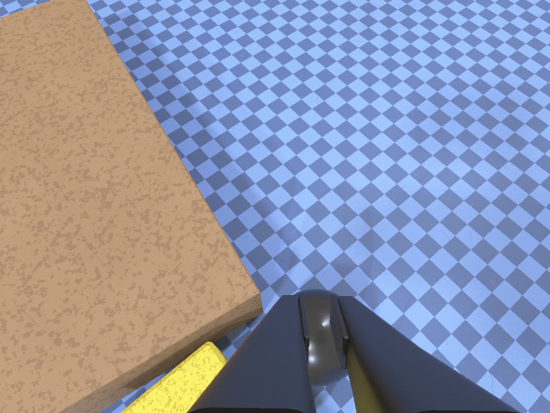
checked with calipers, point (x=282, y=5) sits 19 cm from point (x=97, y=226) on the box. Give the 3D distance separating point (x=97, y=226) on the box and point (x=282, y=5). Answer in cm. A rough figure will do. From what you told me, 19 cm.
